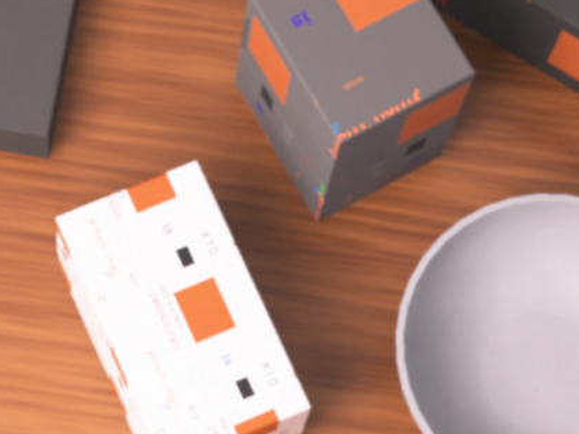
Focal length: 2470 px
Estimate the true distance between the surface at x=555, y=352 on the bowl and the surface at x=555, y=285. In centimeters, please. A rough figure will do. Approximately 3 cm
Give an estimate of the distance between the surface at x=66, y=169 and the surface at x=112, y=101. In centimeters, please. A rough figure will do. Approximately 4 cm
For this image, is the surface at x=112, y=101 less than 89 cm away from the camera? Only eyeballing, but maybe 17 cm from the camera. No
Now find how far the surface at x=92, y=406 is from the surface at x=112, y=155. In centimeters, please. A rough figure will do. Approximately 12 cm
